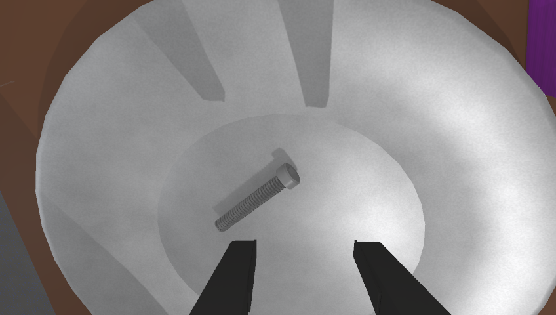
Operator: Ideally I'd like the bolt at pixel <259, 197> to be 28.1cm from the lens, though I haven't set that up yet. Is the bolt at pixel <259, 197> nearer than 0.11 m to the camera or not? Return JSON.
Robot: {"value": false}
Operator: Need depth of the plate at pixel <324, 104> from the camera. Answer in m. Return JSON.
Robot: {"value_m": 0.132}
